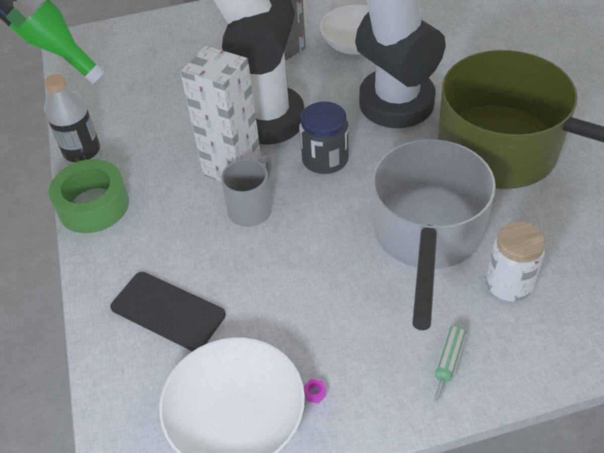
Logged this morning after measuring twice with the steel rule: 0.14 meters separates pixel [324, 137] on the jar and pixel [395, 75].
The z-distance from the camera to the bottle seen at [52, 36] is 1.061 meters.
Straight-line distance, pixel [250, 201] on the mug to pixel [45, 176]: 1.068 meters.
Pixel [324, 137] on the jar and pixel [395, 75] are 0.14 meters apart.
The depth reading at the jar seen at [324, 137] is 1.015 meters.
